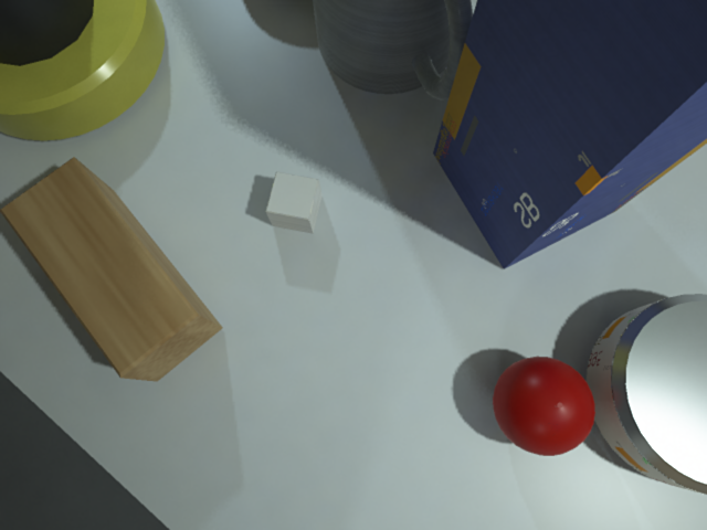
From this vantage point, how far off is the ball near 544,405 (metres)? 0.21 m.
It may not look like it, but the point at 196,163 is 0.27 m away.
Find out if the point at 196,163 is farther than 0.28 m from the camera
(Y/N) N.
